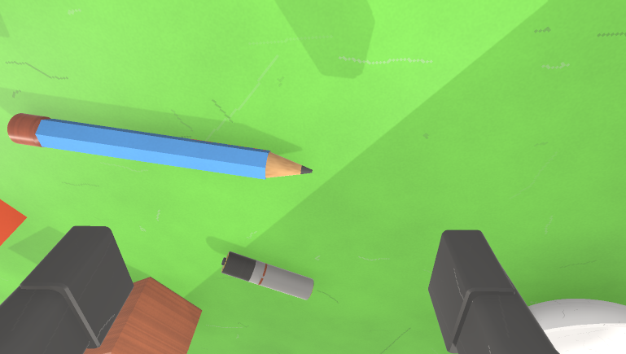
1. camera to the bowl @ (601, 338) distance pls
18.1 cm
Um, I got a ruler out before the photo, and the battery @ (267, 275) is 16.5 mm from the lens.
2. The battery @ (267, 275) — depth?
That 16.5 mm doesn't fit this picture. I'd estimate 16.5 cm.
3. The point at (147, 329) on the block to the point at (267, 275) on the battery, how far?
7.3 cm
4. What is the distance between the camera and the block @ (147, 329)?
18.2 cm
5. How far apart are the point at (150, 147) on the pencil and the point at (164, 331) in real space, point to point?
12 cm
